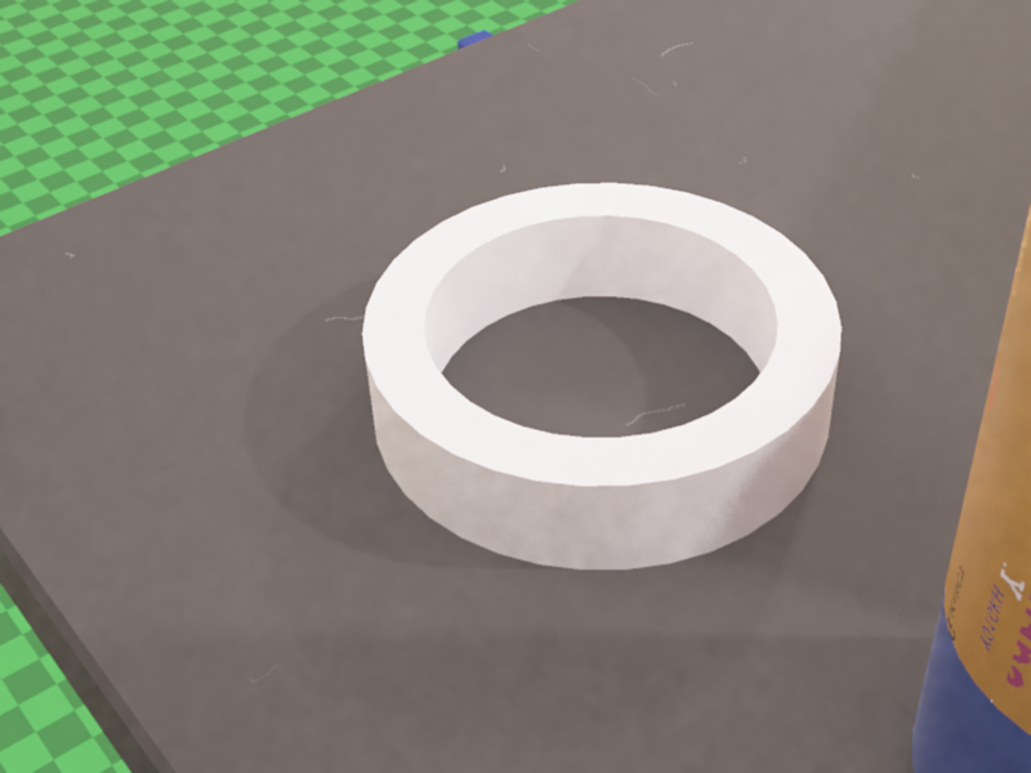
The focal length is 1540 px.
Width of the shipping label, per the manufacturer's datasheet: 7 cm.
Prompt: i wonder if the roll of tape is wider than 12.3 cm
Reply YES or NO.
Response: NO

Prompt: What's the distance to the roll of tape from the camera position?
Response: 29.4 cm

